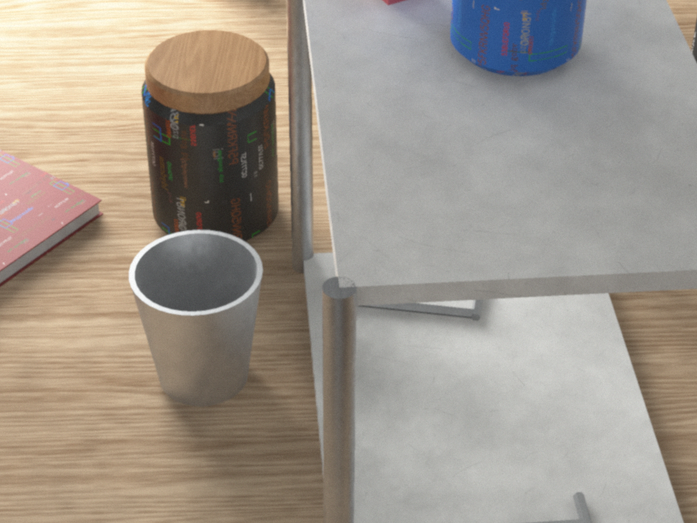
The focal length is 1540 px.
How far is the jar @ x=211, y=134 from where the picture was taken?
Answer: 93.2 cm
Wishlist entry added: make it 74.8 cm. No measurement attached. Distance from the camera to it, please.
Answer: 93.2 cm
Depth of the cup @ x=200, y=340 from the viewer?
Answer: 83.9 cm
